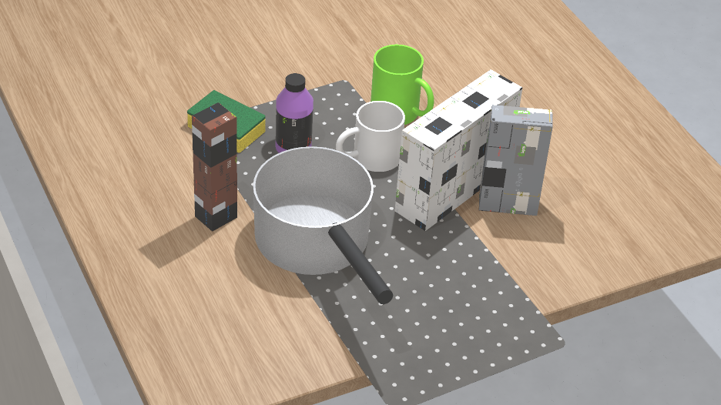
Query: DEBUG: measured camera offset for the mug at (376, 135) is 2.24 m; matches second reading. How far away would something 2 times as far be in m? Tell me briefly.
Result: Going by the figure you gave, it's 4.48 m.
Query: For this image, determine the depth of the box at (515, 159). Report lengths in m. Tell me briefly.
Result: It's 2.16 m away.
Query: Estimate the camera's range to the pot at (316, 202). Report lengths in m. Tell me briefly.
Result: Depth: 2.23 m.
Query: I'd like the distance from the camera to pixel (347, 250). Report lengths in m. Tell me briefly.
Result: It's 2.01 m away.
